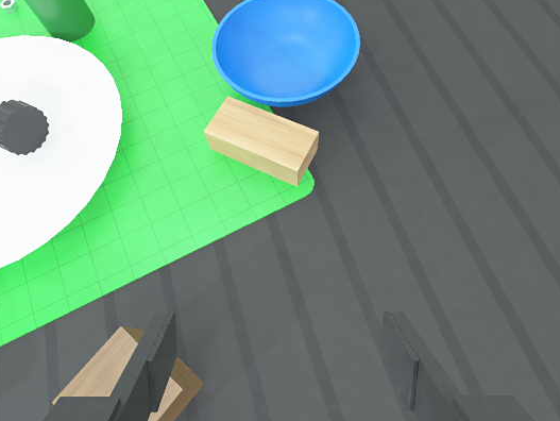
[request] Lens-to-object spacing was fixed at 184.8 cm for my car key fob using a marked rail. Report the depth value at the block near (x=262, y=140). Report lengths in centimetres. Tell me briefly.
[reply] Roughly 25.4 cm.
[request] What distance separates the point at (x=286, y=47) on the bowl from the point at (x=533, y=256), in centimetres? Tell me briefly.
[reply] Roughly 23.9 cm.
